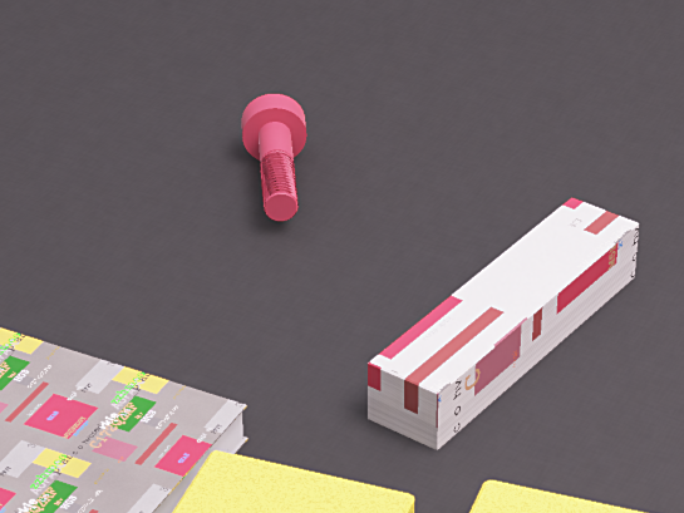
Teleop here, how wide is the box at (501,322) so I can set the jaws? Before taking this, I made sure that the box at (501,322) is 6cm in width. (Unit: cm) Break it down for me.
True size = 6.0 cm (from the question)
There's nothing to calculate: the width is 6.0 cm.
